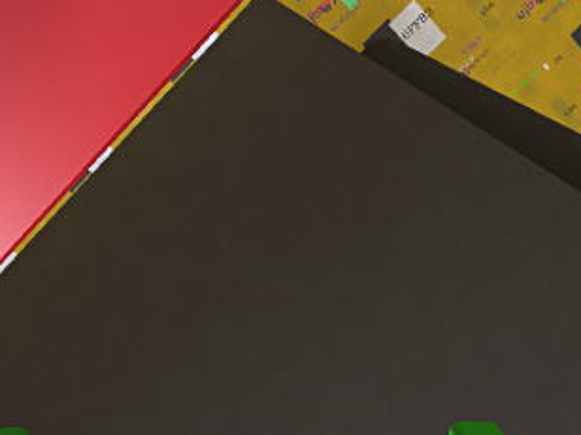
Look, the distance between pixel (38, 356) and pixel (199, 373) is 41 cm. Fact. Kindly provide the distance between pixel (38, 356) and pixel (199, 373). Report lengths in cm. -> 41
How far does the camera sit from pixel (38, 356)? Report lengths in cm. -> 94.5
